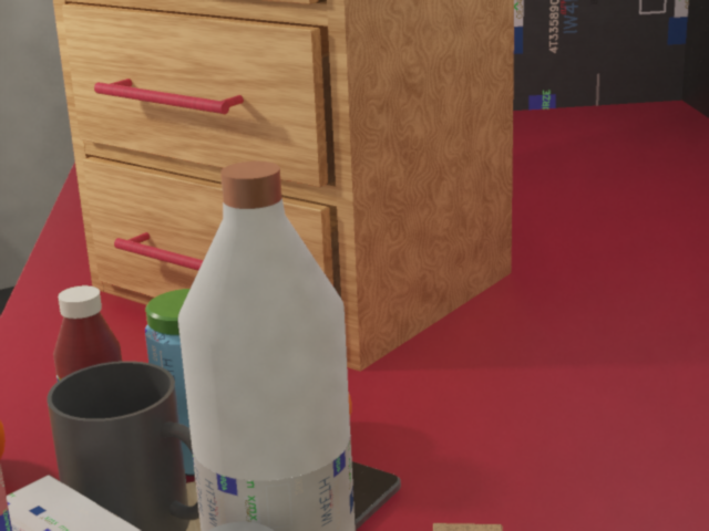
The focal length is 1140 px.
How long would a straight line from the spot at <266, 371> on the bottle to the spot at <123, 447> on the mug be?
228 millimeters

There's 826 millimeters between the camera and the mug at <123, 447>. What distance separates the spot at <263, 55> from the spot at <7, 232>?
2540 millimeters

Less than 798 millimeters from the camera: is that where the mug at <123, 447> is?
no

